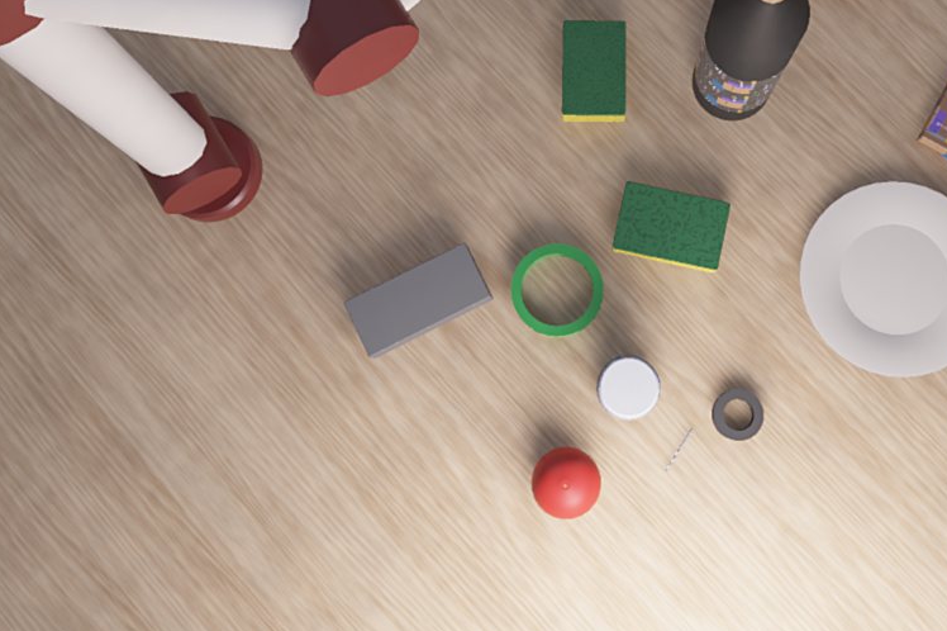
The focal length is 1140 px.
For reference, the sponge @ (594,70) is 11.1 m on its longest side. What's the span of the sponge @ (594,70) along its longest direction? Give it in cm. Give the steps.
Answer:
11.1 m can't be right, so I'll go by the picture.
Distance from the camera ≈ 123.1 cm
Edges: (594, 20), (594, 121)
Size in the image = 121 - 20 = 101 px
Physical size = distance from the camera × size in the image / focal length = 123.1 × 101 / 1140 = 10.9 cm
